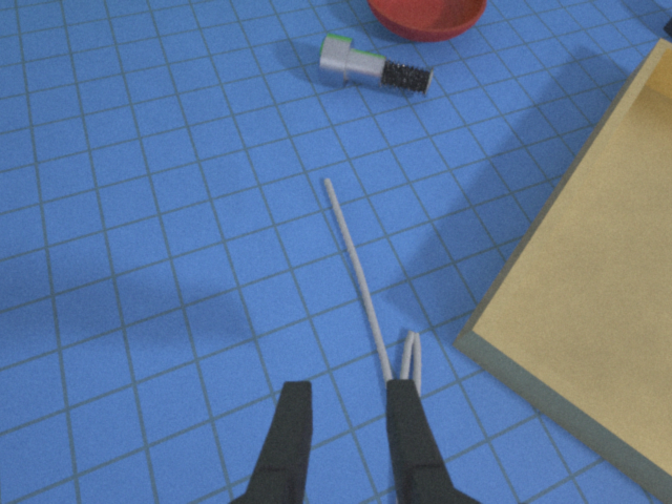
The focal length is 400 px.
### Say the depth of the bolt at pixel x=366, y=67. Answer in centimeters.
25.7

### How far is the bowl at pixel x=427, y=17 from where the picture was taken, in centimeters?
30.9

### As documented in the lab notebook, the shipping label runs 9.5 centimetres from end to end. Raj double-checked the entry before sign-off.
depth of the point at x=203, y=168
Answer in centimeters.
24.6

